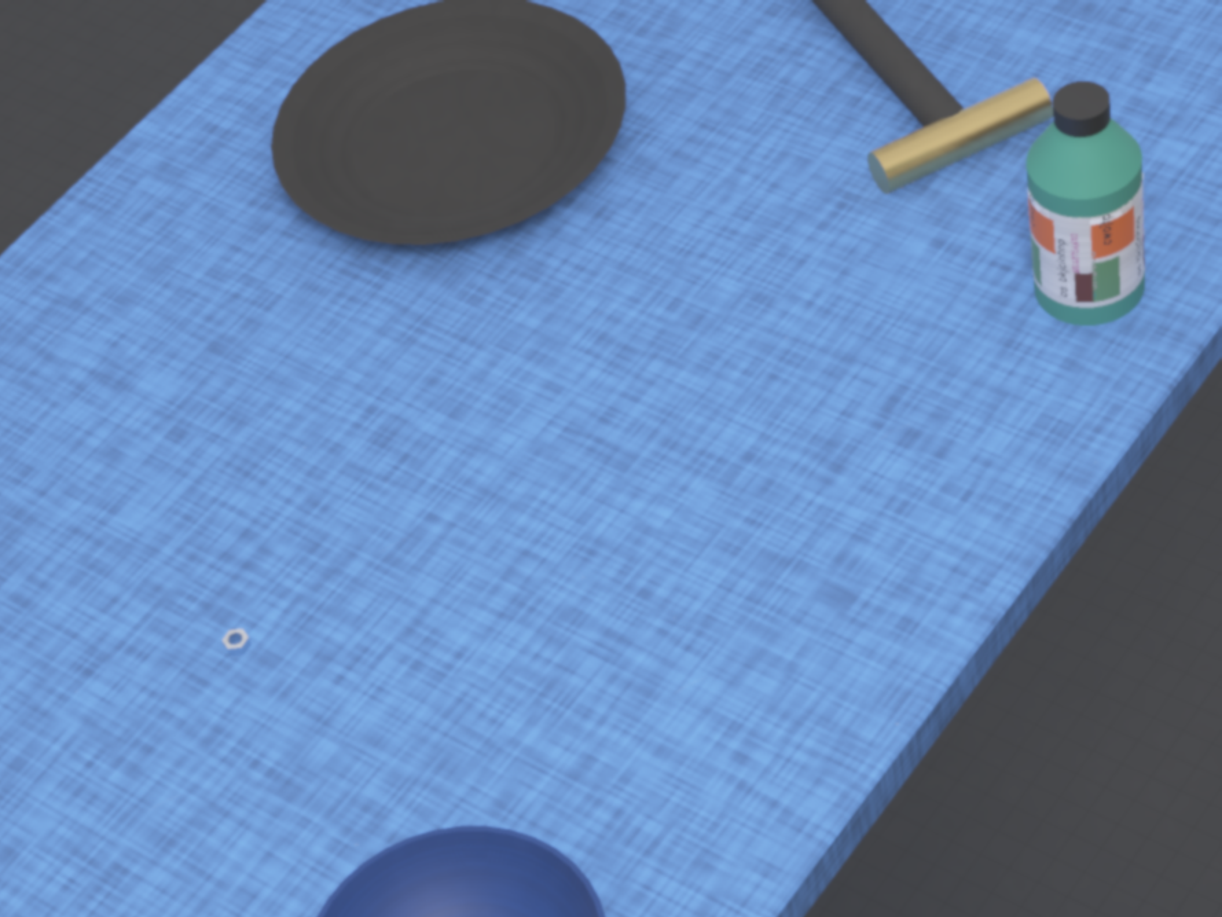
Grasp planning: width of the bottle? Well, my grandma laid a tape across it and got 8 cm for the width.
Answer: In reality, the bottle is 8 cm wide.
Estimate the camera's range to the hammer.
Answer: In camera coordinates, the hammer has a depth of 235 cm.
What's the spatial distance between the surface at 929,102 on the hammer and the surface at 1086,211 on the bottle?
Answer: The 3D distance between the surface at 929,102 on the hammer and the surface at 1086,211 on the bottle comes to 26 cm.
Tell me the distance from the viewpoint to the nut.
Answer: The z-distance from the camera to the nut is 216 cm.
